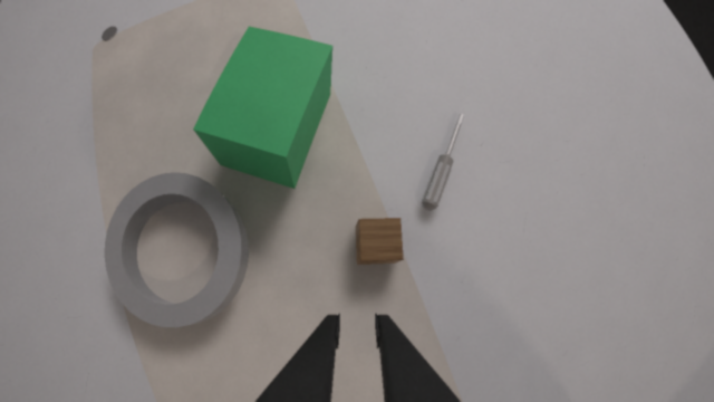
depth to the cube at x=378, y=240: 22.8 cm
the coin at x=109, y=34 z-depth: 28.1 cm
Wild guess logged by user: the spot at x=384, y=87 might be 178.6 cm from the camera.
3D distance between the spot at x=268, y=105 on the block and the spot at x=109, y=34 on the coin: 24.5 cm
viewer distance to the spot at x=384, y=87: 28.9 cm
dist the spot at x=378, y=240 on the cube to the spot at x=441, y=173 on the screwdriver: 7.4 cm
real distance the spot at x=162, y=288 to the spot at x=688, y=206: 54.6 cm
